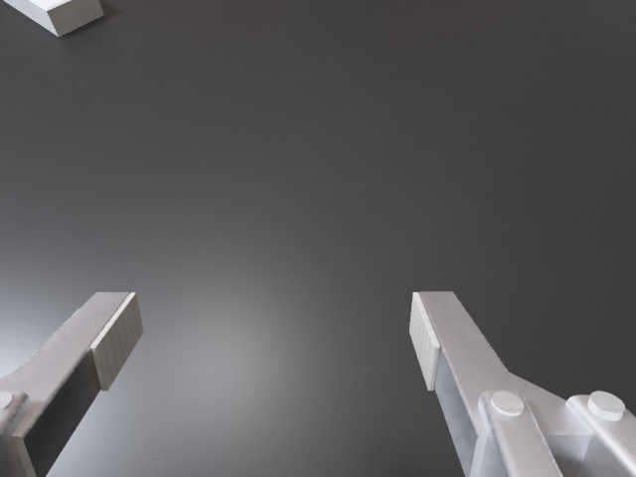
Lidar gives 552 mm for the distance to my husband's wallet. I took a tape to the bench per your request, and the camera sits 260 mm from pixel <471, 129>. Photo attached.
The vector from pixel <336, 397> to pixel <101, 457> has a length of 87 mm.
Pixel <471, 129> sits 260 mm from the camera.
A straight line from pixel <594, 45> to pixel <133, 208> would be 329 mm long.
